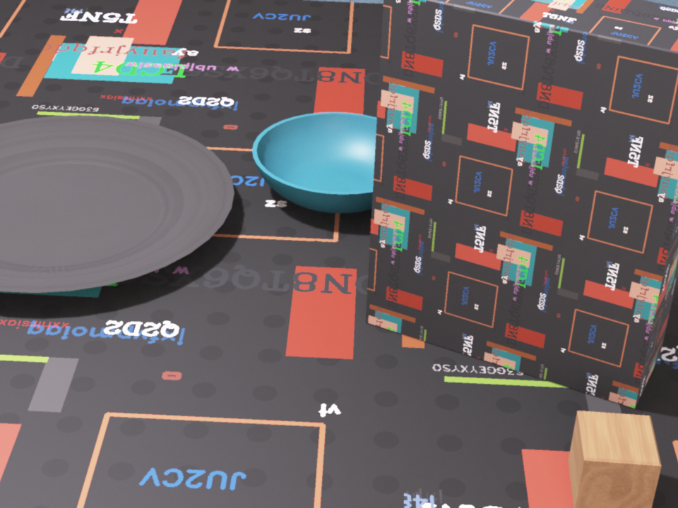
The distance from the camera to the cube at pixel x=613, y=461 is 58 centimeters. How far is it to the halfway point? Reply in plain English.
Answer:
Going by the figure you gave, it's 29 centimeters.
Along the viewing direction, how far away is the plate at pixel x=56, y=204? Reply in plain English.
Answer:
It's 81.7 centimeters away.
